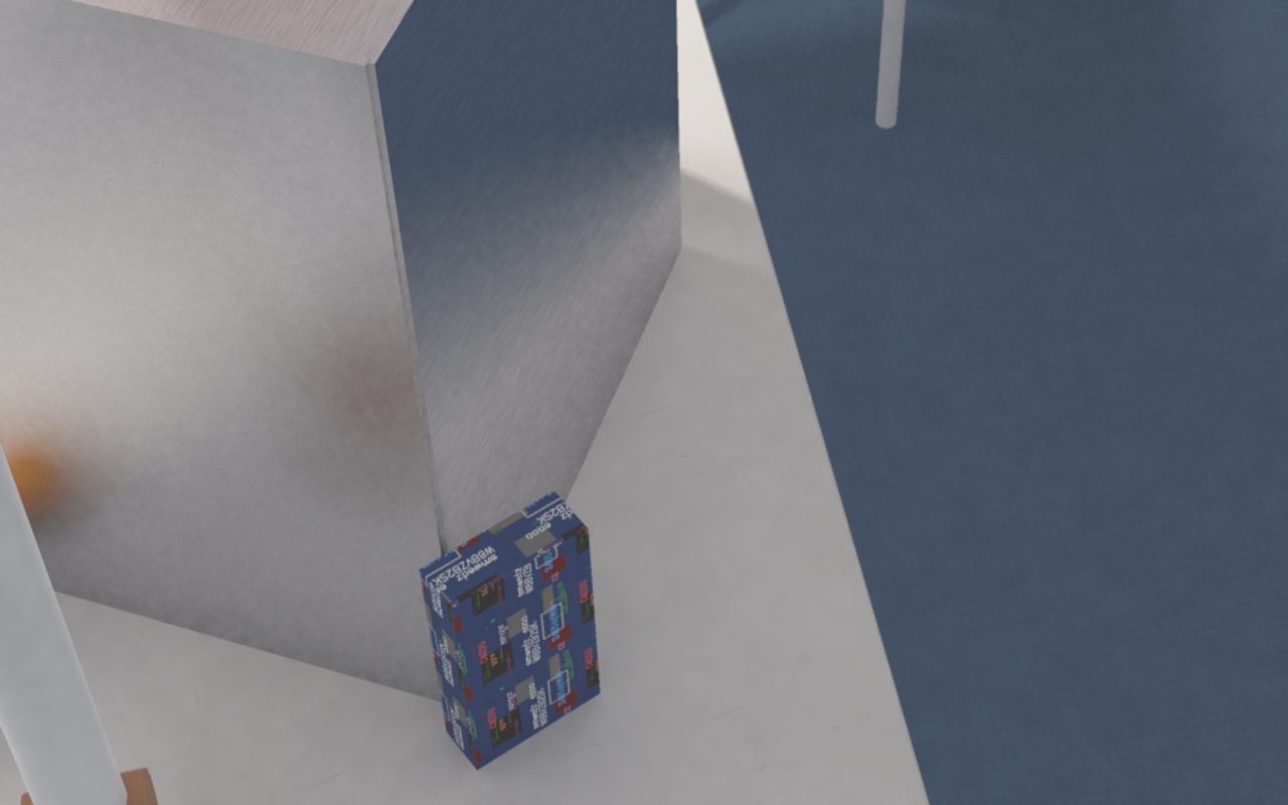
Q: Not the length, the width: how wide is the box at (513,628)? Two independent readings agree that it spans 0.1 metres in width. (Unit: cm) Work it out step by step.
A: Real size ≈ 10.0 cm (as stated)
There's nothing to calculate: the width is 10.0 cm.
